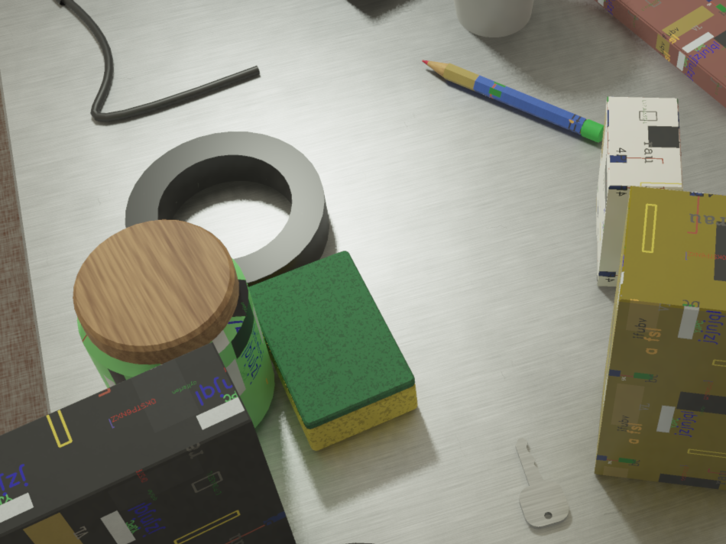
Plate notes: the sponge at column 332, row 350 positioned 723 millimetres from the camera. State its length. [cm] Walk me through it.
Distance from the camera ≈ 72.3 cm (your figure)
Opposite edges: (297, 268), (369, 427)
Size in pixels = √((369 - 297)² + (427 - 268)²) = 175 px
Focal length ≈ 1220 px
Physical size = distance from the camera × size in pixels / focal length = 72.3 × 175 / 1220 = 10.4 cm
